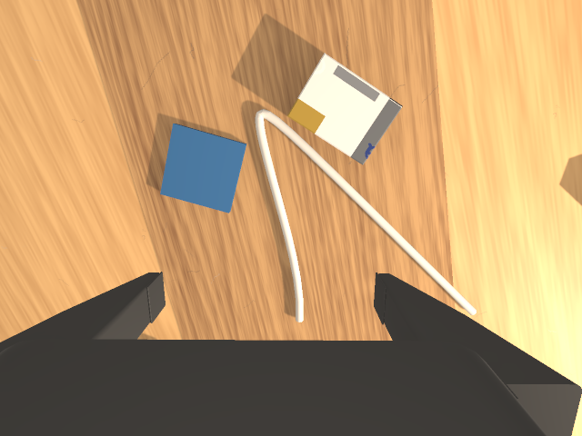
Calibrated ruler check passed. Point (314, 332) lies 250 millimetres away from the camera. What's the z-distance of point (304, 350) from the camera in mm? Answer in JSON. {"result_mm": 53}
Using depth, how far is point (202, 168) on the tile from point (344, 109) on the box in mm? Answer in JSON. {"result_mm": 94}
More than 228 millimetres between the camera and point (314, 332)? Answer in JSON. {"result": true}
